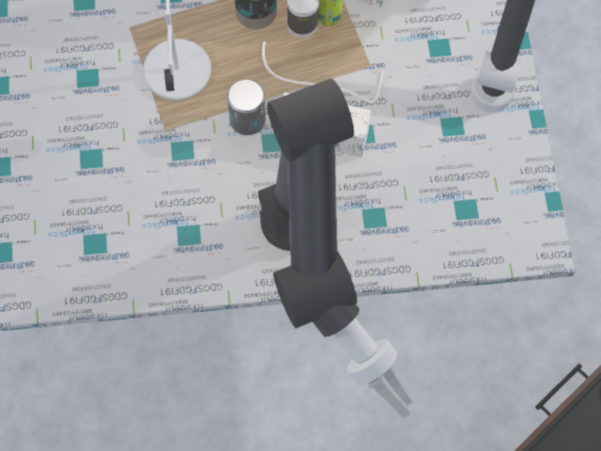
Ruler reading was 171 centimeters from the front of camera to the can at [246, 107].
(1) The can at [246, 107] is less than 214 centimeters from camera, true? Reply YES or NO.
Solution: YES
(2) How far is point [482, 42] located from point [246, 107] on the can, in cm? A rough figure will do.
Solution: 40 centimeters
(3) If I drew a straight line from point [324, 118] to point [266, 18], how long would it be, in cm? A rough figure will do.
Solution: 57 centimeters
